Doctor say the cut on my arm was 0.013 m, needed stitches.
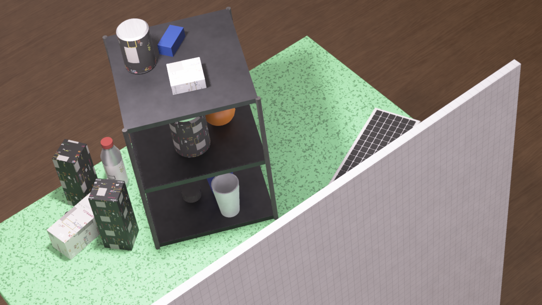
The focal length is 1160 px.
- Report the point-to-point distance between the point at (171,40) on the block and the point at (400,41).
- approx 2.1 m
